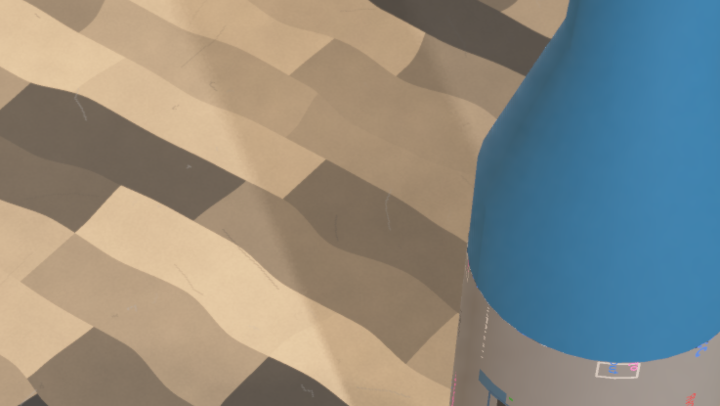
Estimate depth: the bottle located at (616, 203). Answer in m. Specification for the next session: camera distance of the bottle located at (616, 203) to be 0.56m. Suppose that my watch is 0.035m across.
0.459 m

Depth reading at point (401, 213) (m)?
0.672 m

